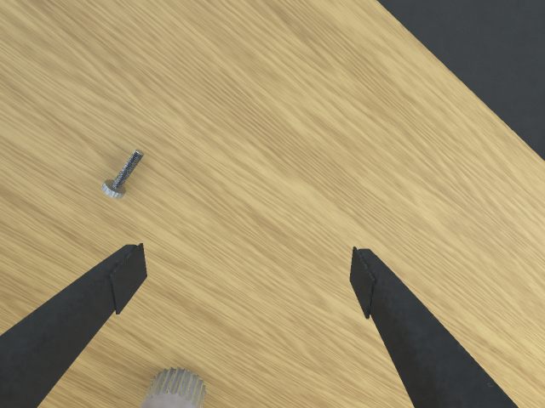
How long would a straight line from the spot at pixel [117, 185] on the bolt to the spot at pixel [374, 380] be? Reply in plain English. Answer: Around 254 millimeters, point to point.
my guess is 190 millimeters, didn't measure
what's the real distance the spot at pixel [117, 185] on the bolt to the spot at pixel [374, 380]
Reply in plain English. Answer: Estimated: 254 millimeters.
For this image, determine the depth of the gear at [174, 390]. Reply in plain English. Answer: It's roughly 235 millimeters from the lens.
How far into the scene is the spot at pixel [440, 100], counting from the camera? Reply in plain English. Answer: About 184 millimeters.
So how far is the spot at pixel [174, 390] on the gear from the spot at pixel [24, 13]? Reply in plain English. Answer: Approximately 274 millimeters.
